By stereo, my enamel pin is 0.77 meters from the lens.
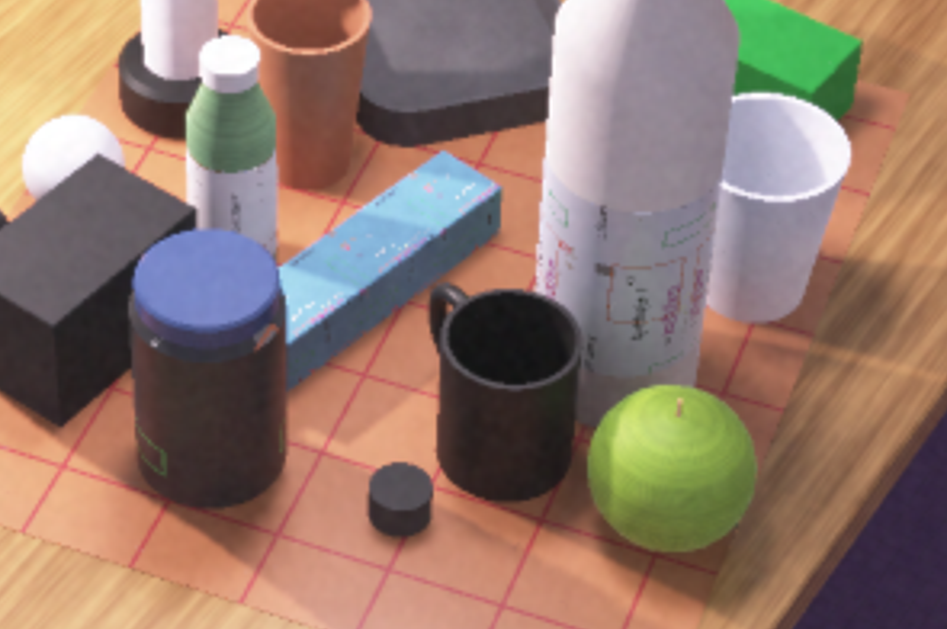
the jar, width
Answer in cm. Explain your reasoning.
Distance ≈ 147.2 cm
Edges: (133, 369), (284, 369)
Span in pixels = 284 - 133 = 151 px
Focal length ≈ 3020 px
Actual span = distance × span in pixels / focal length = 147.2 × 151 / 3020 = 7.4 cm
